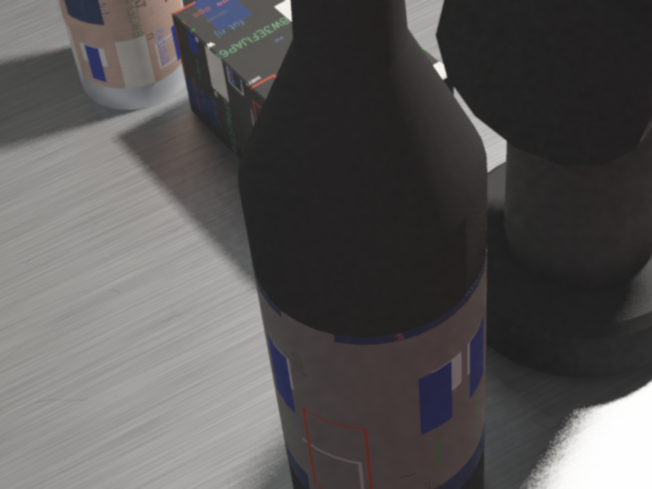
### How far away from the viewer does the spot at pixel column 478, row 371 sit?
48.8 centimeters

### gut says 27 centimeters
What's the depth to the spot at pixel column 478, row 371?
48.8 centimeters

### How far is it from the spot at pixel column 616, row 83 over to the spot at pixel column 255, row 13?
24.3 centimeters

